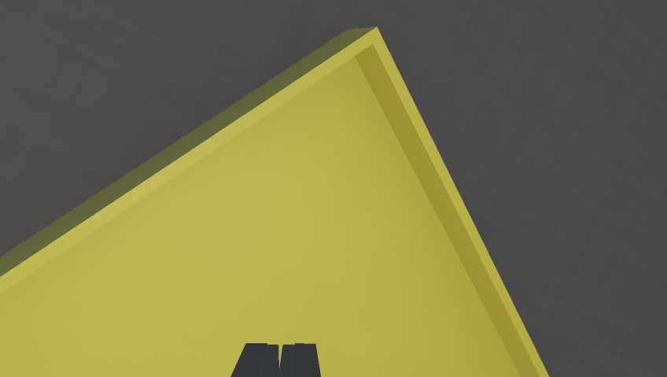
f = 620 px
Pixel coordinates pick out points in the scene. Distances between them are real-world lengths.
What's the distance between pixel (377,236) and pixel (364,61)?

48 mm

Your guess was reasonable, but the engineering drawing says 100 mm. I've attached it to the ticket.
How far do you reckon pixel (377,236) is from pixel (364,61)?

100 mm

